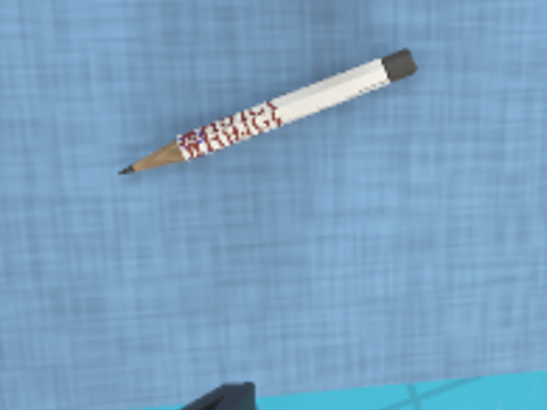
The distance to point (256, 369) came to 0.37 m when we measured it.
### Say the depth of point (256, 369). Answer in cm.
37 cm

